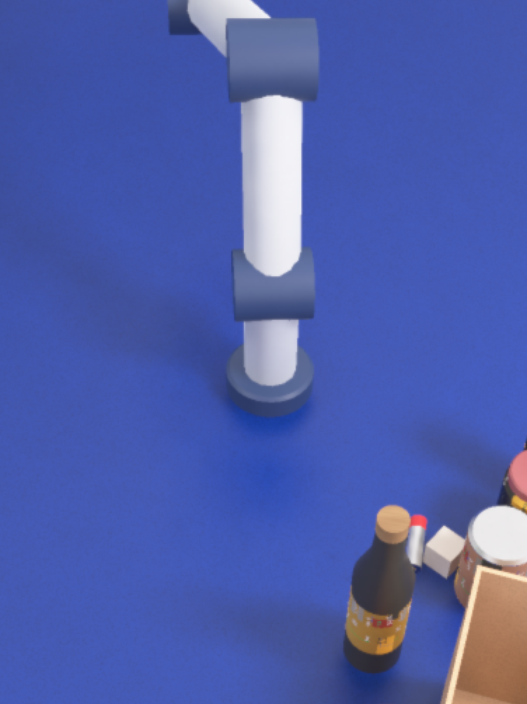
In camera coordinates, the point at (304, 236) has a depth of 168.2 cm.
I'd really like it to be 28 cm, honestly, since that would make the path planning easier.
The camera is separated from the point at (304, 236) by 168.2 cm.
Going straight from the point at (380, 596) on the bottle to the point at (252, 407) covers 37.8 cm.
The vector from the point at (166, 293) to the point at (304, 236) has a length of 21.2 cm.
